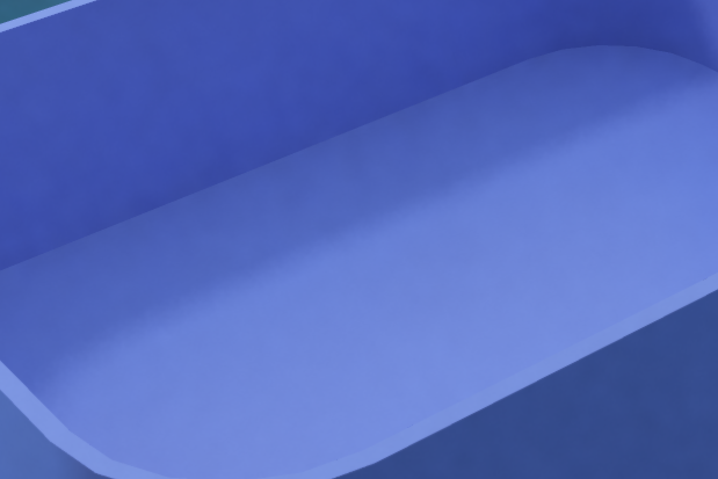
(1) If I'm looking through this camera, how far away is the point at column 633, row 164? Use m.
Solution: Estimated at 0.532m.
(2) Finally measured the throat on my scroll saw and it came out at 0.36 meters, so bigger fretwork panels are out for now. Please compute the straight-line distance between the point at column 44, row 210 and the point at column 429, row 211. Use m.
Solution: It comes to 0.101m.
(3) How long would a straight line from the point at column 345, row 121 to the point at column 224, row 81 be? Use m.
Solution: The distance is about 0.046m.
